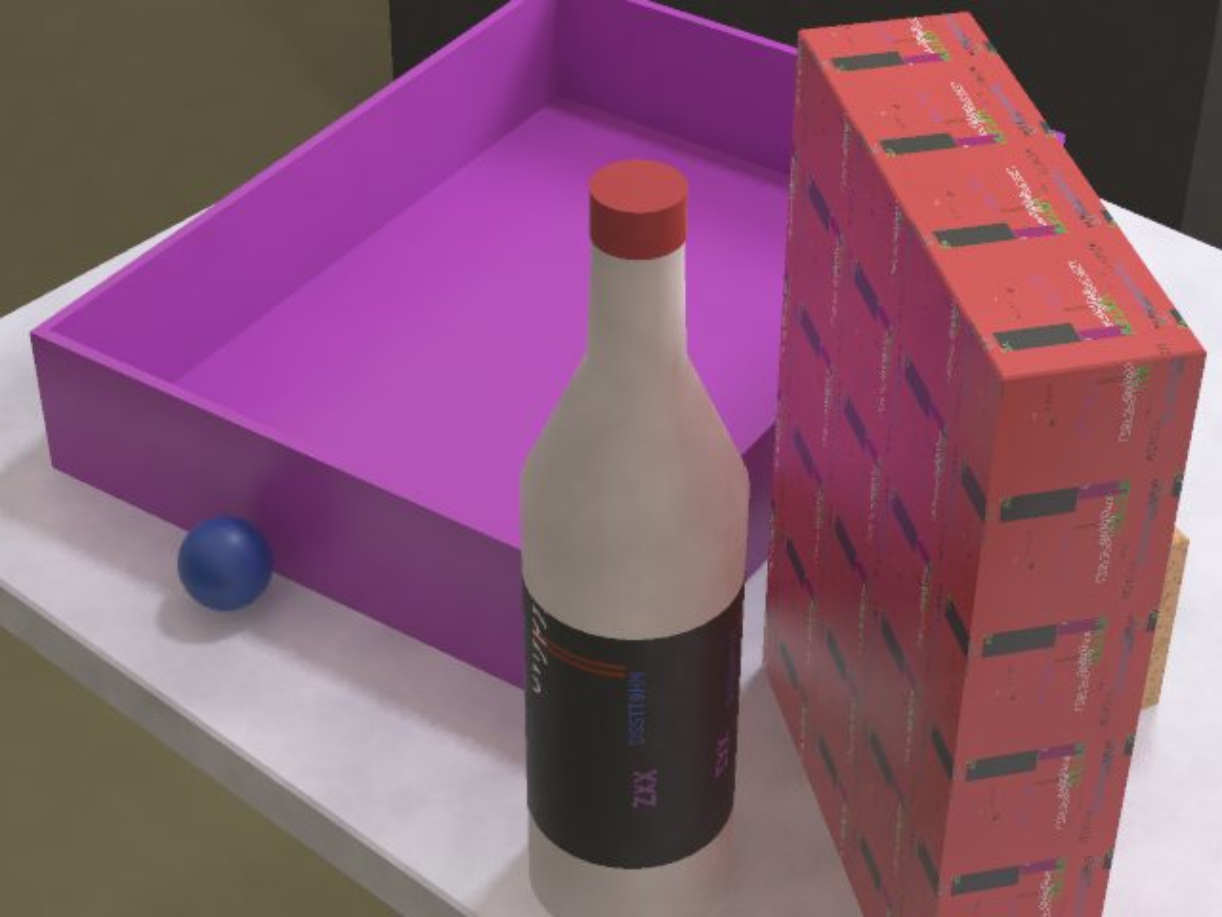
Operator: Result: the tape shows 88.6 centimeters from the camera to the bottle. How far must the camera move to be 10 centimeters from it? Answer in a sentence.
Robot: Going by the figure you gave, it's 78.6 centimeters.
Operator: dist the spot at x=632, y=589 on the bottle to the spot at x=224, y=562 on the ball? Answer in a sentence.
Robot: Measured point to point, the spot at x=632, y=589 on the bottle and the spot at x=224, y=562 on the ball are 30.1 centimeters apart.
